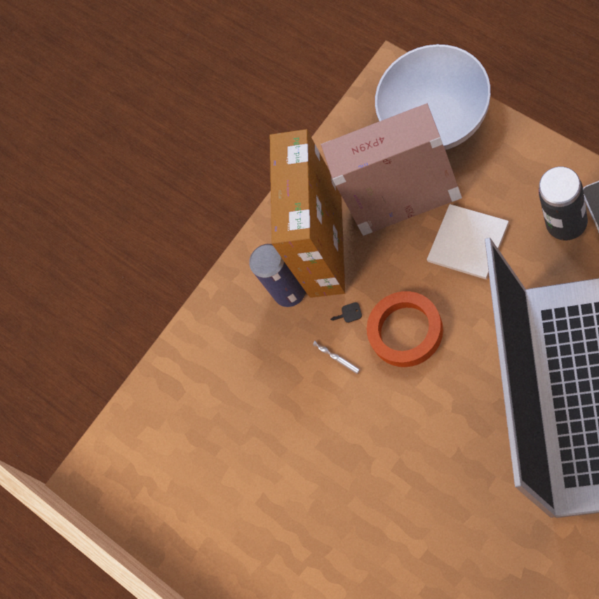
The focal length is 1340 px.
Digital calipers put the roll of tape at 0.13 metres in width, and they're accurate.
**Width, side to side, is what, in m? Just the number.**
0.13

